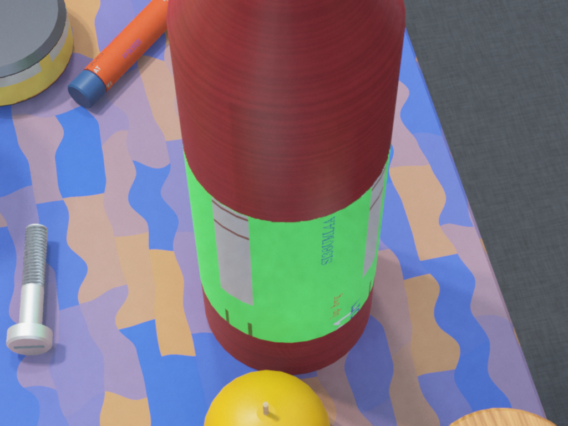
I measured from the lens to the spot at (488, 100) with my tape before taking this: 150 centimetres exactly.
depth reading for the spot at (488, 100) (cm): 150
